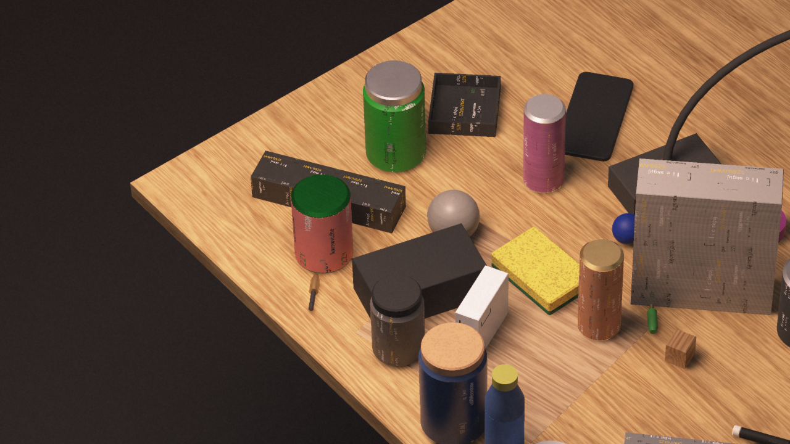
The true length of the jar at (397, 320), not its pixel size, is 0.4 ft.
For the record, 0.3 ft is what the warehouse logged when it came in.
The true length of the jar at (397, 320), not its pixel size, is 0.3 ft.
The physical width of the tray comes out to 0.2 ft.
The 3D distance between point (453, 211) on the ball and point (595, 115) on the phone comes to 0.8 ft.
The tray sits 10.1 ft from the camera.
